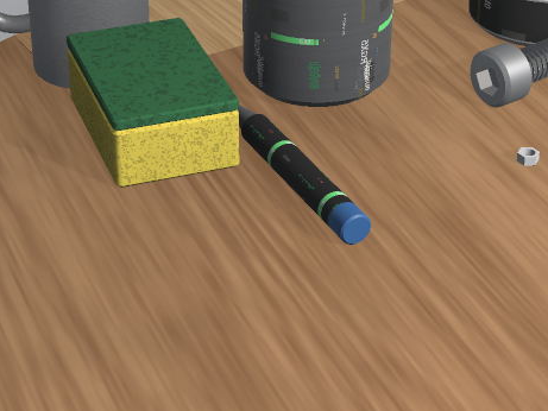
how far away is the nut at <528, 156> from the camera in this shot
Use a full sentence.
The distance from the camera to the nut at <528, 156> is 80.1 cm.

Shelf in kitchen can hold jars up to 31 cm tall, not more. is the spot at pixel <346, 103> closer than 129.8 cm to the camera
yes

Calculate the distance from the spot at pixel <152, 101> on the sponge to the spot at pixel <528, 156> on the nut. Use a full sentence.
The straight-line distance between the spot at pixel <152, 101> on the sponge and the spot at pixel <528, 156> on the nut is 18.7 cm.

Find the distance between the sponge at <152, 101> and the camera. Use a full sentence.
The range from the camera to the sponge at <152, 101> is 77.8 cm.

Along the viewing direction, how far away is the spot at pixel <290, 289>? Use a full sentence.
Along the camera's viewing axis, the spot at pixel <290, 289> is 71.4 cm out.

